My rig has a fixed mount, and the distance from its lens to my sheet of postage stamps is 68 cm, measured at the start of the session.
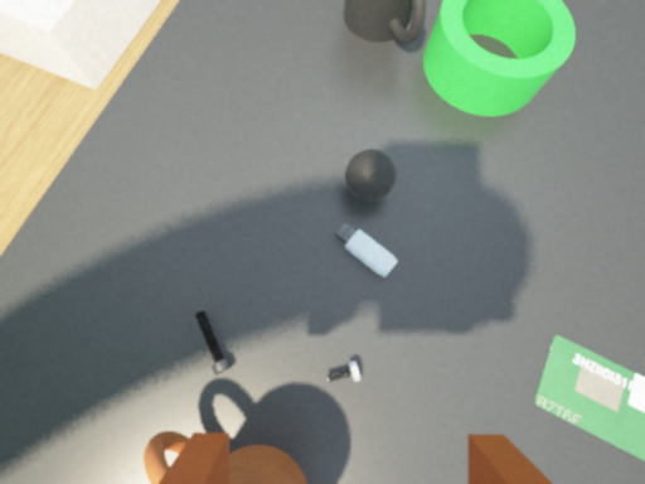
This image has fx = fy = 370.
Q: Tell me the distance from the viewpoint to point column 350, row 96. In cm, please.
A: 33
